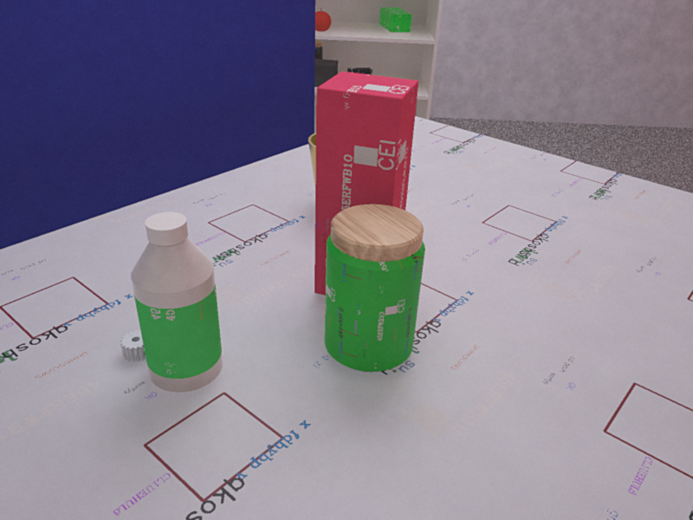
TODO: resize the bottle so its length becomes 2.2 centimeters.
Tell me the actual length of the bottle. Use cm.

15.1

